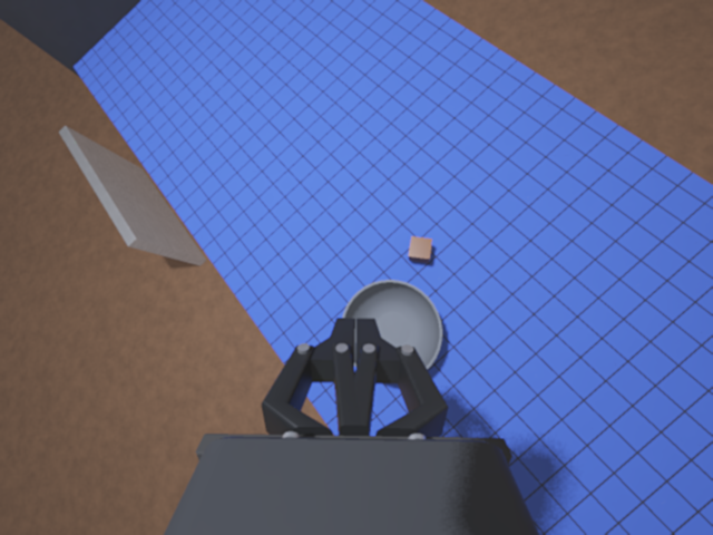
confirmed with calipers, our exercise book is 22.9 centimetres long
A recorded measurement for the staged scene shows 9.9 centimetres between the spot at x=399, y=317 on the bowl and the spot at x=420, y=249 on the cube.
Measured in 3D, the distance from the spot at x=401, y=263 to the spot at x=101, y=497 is 208.2 centimetres.
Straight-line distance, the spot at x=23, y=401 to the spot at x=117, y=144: 167.5 centimetres.
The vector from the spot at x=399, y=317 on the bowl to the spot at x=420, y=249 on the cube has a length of 9.9 centimetres.
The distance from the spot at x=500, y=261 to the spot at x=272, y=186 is 37.9 centimetres.
